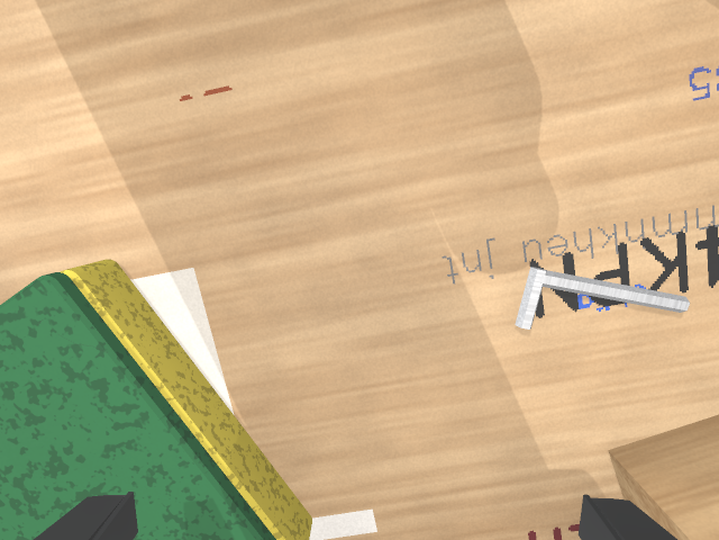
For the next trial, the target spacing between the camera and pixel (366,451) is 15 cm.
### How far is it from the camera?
13.5 cm

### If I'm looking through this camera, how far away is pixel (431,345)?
12.8 cm

